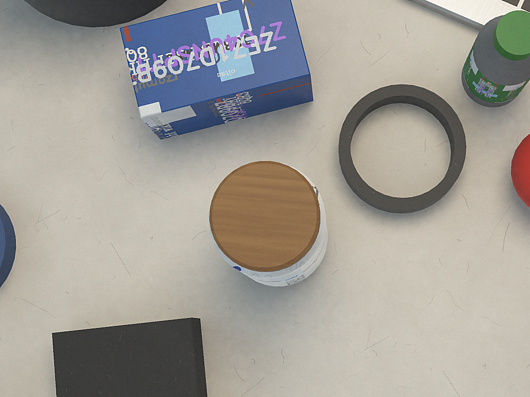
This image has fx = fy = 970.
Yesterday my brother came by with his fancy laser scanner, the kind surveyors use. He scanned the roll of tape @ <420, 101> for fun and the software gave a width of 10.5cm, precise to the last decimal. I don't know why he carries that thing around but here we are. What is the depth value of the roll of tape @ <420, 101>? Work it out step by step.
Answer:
Physical size = 10.5 cm (as stated)
Edges: (355, 194), (446, 103)
Size in pixels = √((446 − 355)² + (194 − 103)²) = 129 px
Distance = focal length × physical size ÷ size in pixels = 970 × 10.5 ÷ 129 = 79.0 cm
